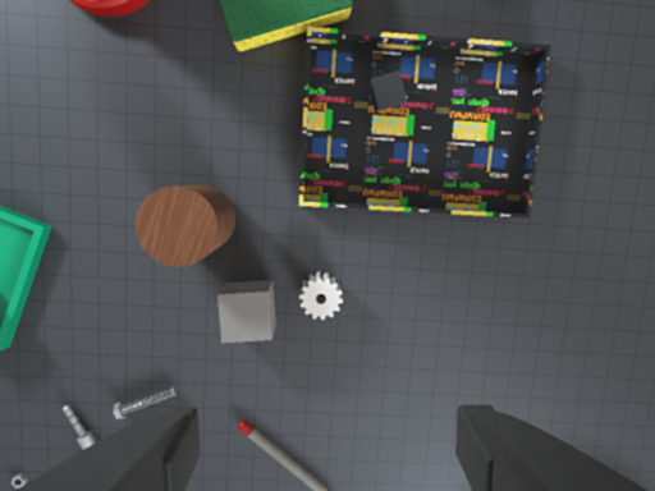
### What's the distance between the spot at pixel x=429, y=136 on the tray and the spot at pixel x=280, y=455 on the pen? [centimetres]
Just about 29.9 centimeters.

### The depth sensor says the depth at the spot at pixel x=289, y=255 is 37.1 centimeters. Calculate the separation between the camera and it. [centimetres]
37.1 centimeters.

